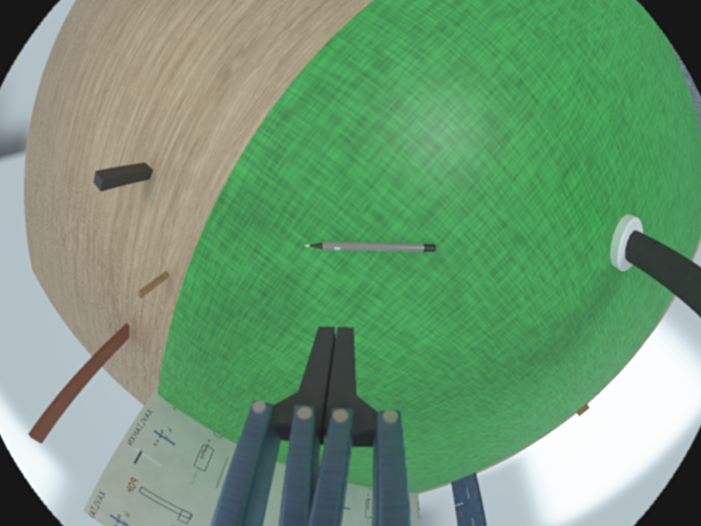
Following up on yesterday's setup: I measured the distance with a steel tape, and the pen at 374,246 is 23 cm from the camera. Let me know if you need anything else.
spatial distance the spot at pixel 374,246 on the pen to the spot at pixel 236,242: 15 cm
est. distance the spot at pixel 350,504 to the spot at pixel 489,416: 55 cm
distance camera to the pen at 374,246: 23 cm
